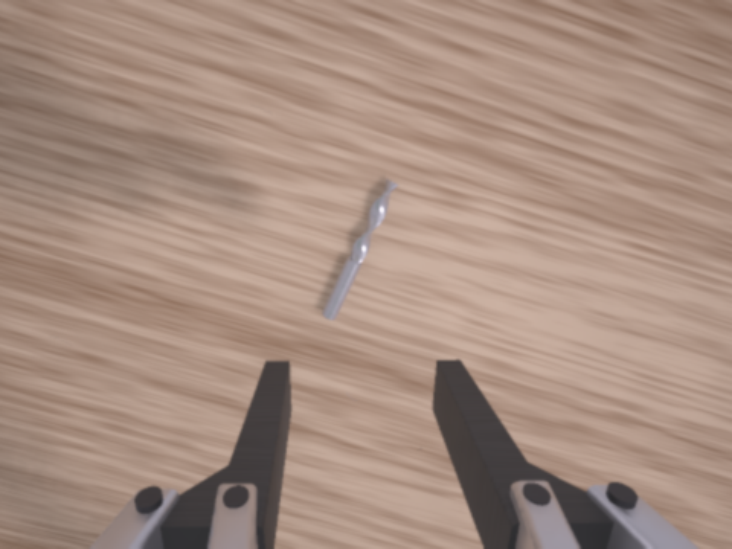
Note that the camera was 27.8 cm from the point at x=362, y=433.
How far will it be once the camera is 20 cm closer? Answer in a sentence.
That would be 7.8 cm.
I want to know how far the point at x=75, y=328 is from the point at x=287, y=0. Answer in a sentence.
It comes to 21.8 cm.
